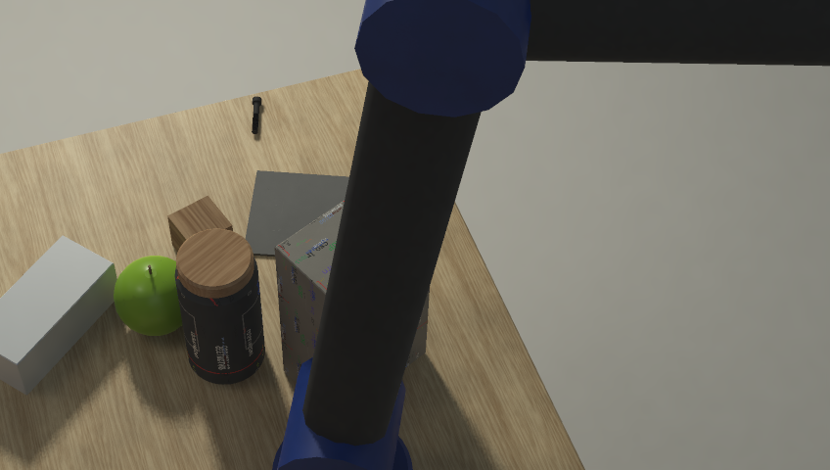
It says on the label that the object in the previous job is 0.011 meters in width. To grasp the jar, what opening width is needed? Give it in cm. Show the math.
Distance ~ 118.8 cm
Edges: (180, 310), (261, 303)
Size in the image = sqrt((261 - 180)**2 + (310 - 303)**2) = 81 px
Focal length ~ 1480 px
Real size = distance * size in the image / focal length = 118.8 * 81 / 1480 = 6.5 cm
